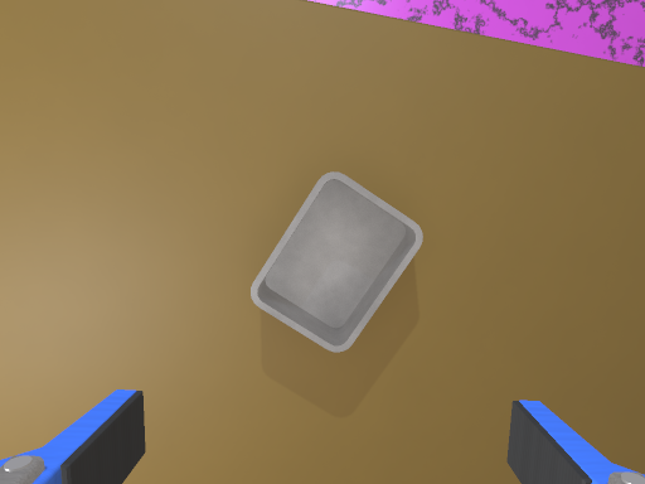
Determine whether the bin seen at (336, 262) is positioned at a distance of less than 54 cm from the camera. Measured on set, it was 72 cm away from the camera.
no
